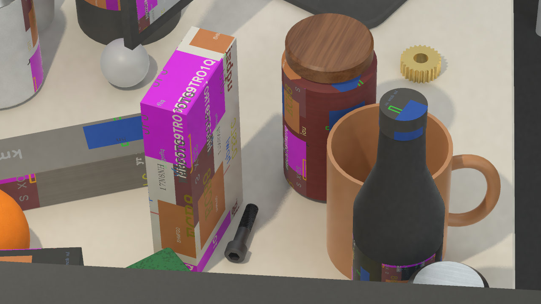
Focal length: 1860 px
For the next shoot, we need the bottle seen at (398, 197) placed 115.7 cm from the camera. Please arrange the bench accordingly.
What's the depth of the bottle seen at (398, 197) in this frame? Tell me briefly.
About 118.1 cm from the camera.
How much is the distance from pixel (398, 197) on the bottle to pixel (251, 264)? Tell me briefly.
Close to 21.7 cm.
